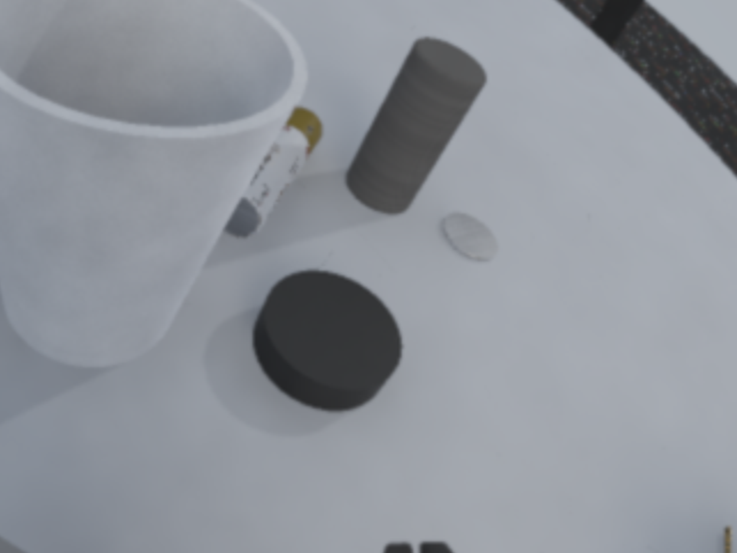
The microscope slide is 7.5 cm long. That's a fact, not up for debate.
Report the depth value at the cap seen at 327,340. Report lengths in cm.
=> 19.6 cm.
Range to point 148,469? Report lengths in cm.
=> 16 cm.
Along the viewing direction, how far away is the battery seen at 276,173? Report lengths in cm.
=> 22.9 cm.
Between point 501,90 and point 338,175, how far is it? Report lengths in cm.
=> 17.1 cm.
